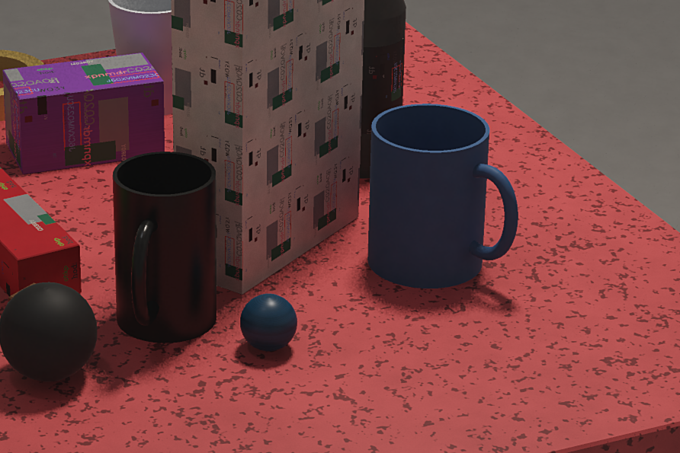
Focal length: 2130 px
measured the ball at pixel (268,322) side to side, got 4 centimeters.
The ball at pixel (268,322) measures 4 centimeters across.
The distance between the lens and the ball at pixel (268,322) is 151 centimeters.
